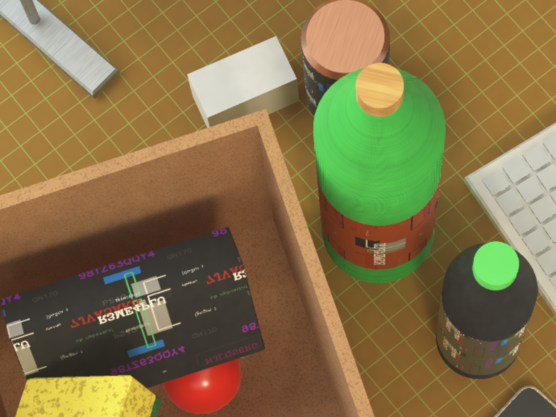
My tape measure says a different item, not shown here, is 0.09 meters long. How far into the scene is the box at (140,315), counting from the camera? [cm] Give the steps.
True span ≈ 16.7 cm
Opposite edges: (18, 361), (248, 288)
Span in the image = √((248 - 18)² + (361 - 288)²) = 241 px
Focal length ≈ 1860 px
Depth = focal length · true span / span in the image = 1860 · 16.7 / 241 = 128.9 cm
